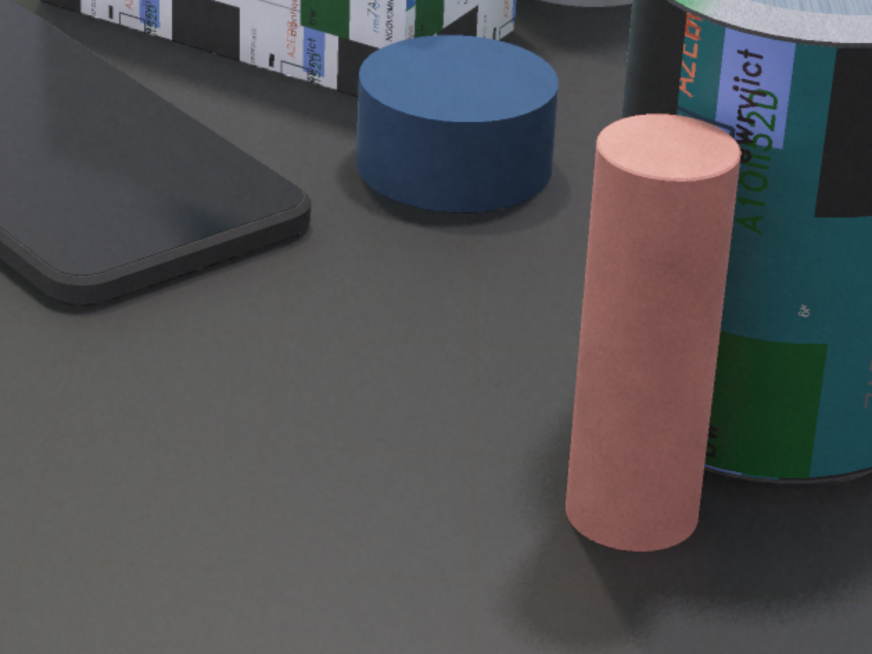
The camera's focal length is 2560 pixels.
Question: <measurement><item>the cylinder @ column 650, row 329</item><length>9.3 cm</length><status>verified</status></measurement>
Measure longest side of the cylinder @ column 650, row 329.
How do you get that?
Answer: Real span ≈ 9.3 cm (your figure)
Answer: 9.3 cm
